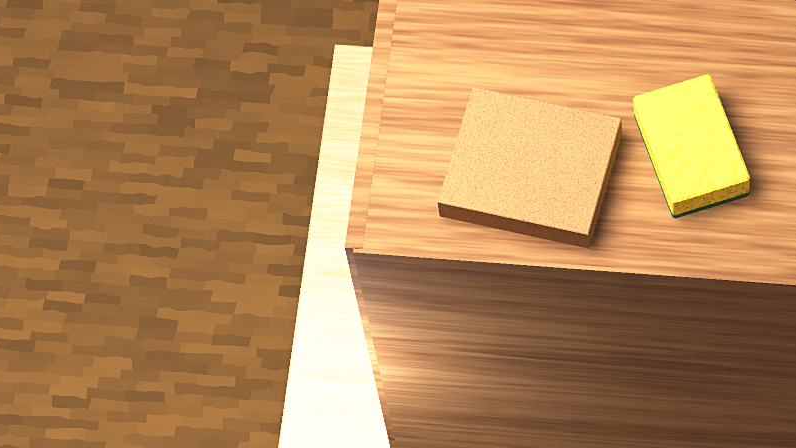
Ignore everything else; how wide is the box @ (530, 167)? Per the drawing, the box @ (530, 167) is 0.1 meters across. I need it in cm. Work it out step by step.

Physical span = 10.0 cm, as given
No estimate is needed, so the answer is 10.0 cm.
